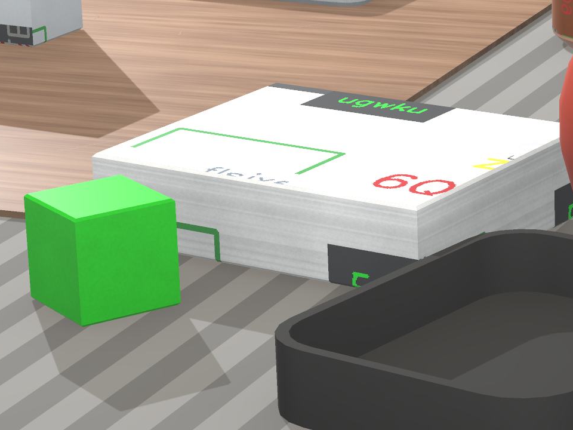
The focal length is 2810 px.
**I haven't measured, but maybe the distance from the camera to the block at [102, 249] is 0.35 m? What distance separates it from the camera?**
0.697 m

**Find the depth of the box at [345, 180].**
0.72 m

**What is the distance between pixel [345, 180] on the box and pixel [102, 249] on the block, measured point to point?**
0.067 m

